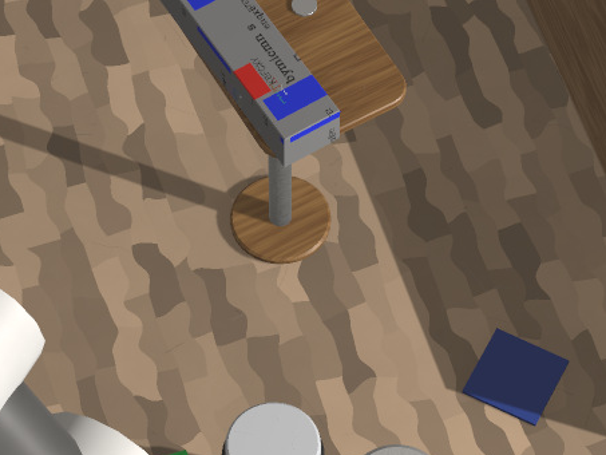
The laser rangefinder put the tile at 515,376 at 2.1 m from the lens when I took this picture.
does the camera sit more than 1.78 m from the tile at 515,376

Yep.

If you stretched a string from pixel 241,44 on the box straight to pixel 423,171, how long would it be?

0.35 m.

